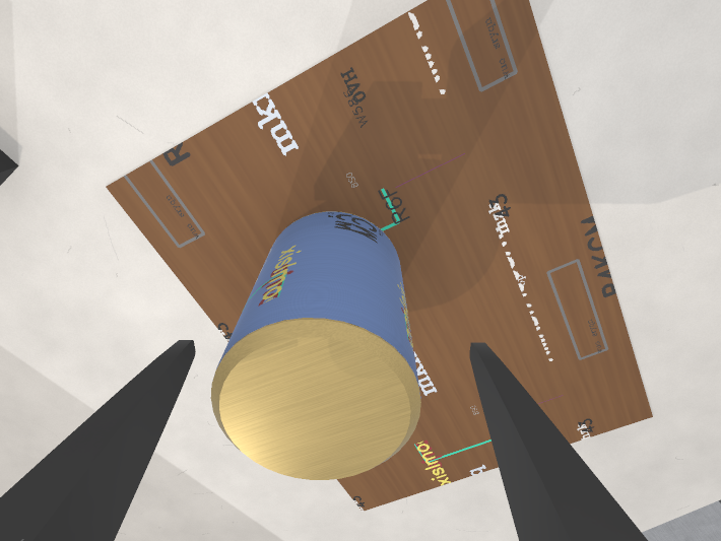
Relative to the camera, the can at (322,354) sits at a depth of 6 in.
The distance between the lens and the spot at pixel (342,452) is 6 in.
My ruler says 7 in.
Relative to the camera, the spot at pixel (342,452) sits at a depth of 7 in.
